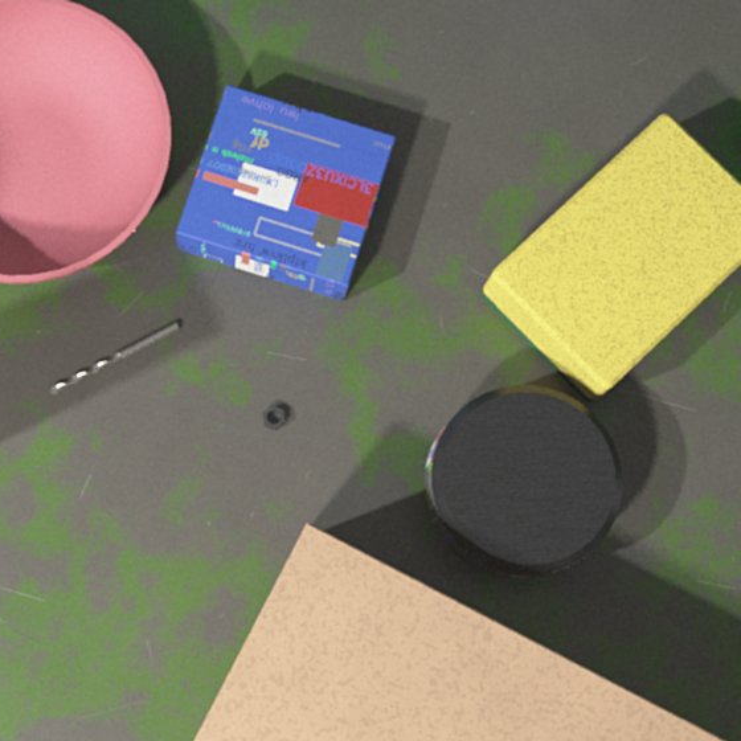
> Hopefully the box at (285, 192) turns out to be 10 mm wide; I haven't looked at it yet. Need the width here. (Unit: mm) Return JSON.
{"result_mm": 82}
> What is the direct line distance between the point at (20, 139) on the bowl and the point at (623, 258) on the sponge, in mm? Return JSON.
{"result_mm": 288}
